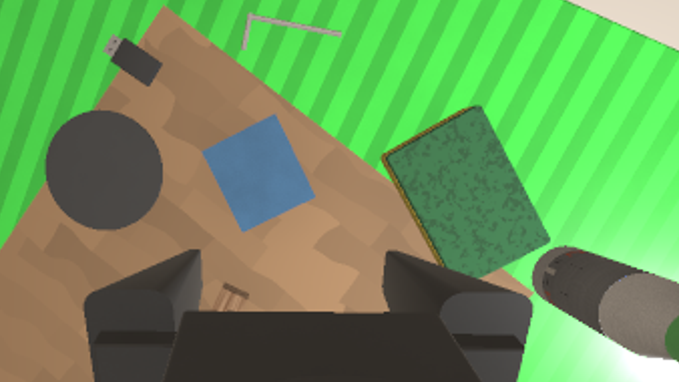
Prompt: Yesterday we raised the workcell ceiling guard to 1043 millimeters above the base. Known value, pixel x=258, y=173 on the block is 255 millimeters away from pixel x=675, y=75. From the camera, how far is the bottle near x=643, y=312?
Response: around 242 millimeters

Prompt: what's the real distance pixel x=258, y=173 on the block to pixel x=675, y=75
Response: 255 millimeters

